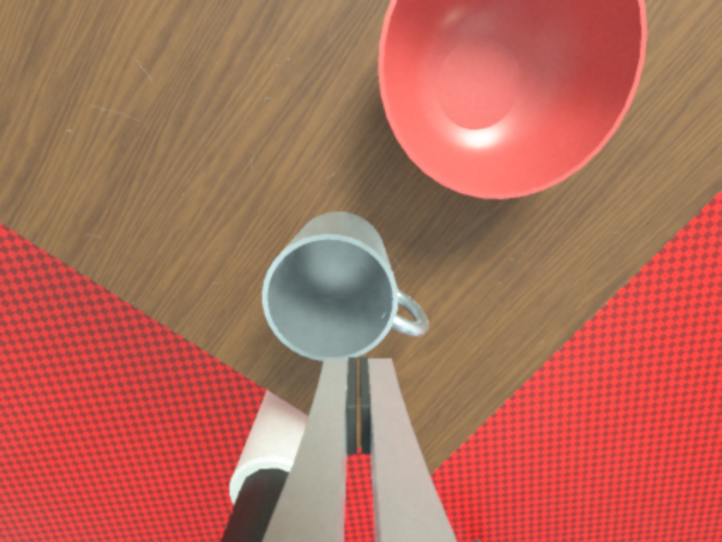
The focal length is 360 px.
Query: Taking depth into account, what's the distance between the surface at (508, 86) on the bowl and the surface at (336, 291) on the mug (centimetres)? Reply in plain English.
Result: Around 21.3 centimeters.
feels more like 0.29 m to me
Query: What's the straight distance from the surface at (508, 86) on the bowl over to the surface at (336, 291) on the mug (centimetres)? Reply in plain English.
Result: They're about 21.3 centimeters apart.
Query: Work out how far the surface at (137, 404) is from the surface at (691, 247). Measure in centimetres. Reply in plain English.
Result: Estimated: 208.8 centimeters.
